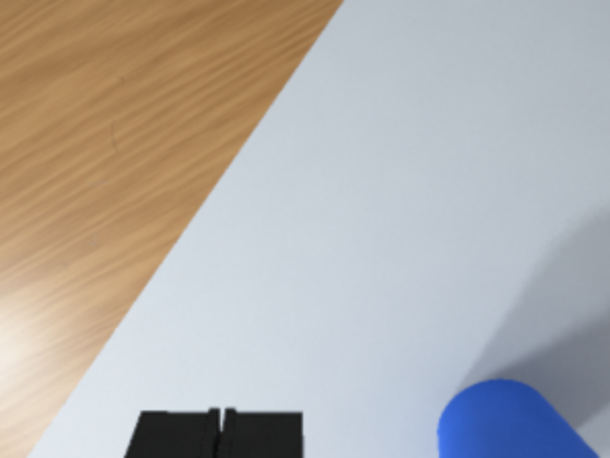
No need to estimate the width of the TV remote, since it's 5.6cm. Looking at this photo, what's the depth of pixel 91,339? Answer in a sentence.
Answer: Measured from the camera, pixel 91,339 is 30.8cm away.
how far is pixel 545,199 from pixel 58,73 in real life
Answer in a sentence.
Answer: A straight line from pixel 58,73 to pixel 545,199 would be 19.5cm long.
